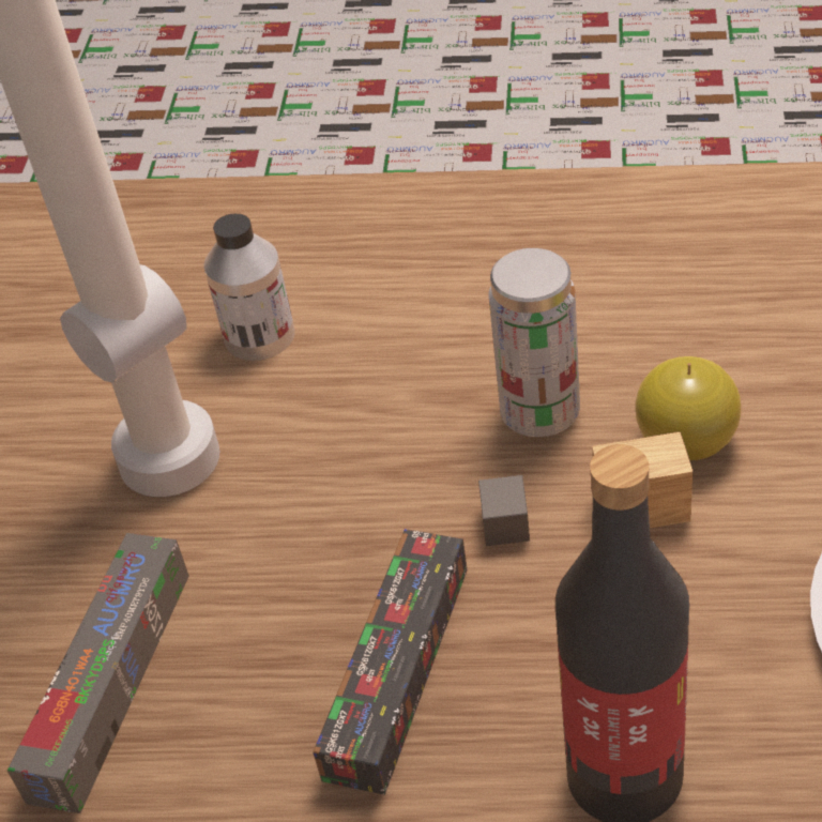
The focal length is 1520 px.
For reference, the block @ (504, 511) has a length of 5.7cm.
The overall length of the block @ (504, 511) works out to 5.7cm.
